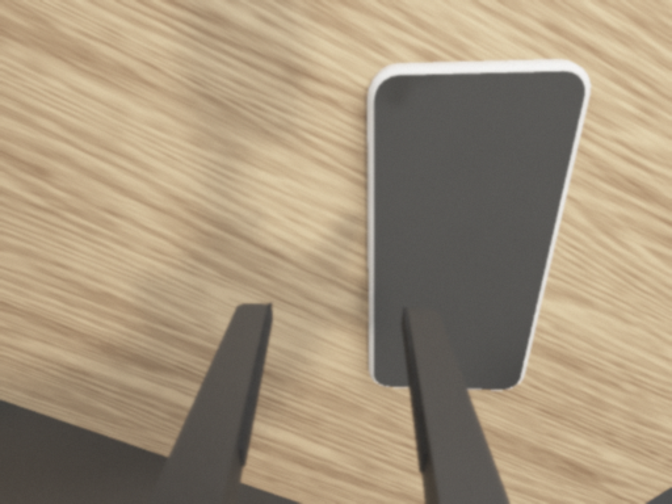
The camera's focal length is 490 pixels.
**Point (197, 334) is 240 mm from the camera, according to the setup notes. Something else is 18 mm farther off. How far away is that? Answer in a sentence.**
Going by the figure you gave, it's 258 mm.

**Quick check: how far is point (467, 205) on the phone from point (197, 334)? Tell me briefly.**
Straight line: 141 mm.

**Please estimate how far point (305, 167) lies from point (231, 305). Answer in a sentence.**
It comes to 78 mm.

